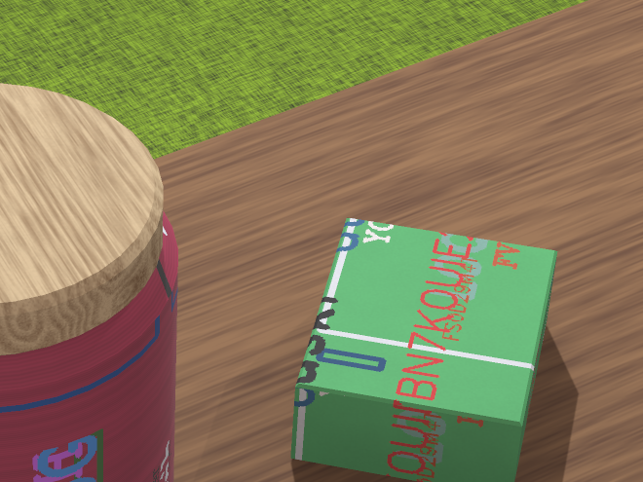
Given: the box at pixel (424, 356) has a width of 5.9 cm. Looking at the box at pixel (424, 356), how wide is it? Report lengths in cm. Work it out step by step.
True span ≈ 5.9 cm (from the question)
No estimate is needed, so the answer is 5.9 cm.
